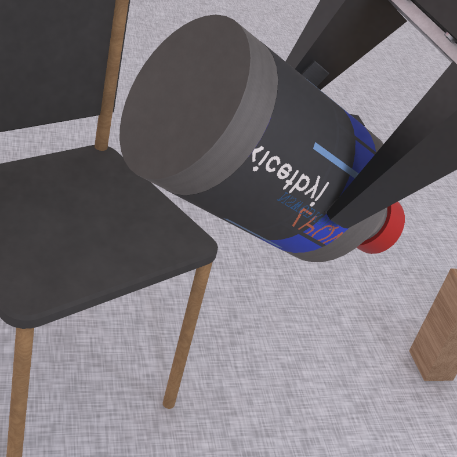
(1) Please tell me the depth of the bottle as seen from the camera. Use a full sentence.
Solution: Seen from the camera, the bottle lies at a depth of 25.1 centimetres.
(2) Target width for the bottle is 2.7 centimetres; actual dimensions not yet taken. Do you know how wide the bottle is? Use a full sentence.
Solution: The width of the bottle is 6.2 centimetres.
